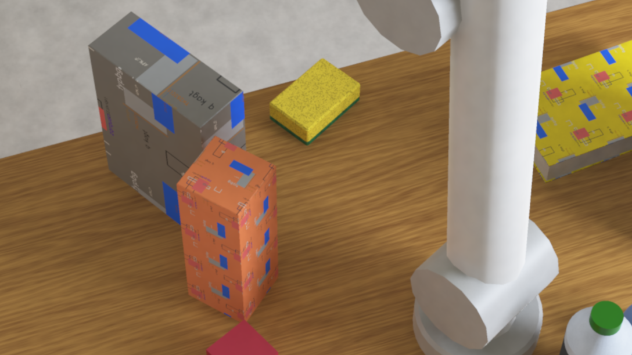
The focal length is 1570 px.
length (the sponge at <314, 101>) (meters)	0.09
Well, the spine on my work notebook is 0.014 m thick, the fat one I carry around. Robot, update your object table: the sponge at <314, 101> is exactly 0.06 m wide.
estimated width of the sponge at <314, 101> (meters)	0.06
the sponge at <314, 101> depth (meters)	1.63
